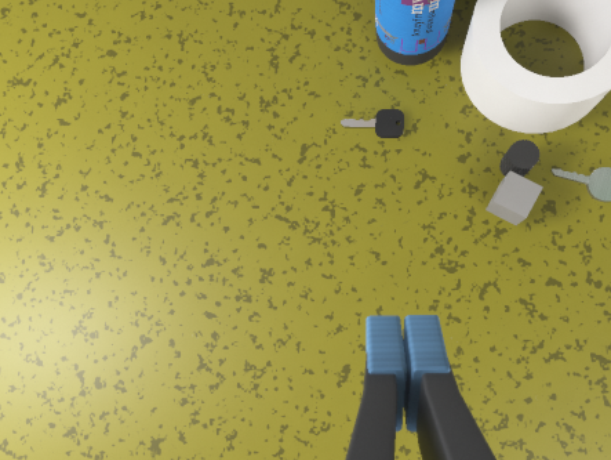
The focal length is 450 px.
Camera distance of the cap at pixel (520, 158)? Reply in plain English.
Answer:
The z-distance from the camera to the cap at pixel (520, 158) is 0.31m.
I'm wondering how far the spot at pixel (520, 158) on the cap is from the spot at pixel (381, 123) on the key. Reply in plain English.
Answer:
As the crow flies, the spot at pixel (381, 123) on the key to the spot at pixel (520, 158) on the cap is 0.108m.
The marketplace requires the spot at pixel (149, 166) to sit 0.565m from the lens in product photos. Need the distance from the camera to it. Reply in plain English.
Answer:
Along the camera's viewing axis, the spot at pixel (149, 166) is 0.388m out.
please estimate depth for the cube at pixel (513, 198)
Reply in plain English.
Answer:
The camera sees the cube at pixel (513, 198) at a depth of 0.305m.
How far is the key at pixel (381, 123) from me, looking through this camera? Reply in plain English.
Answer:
The key at pixel (381, 123) sits 0.356m from the camera.
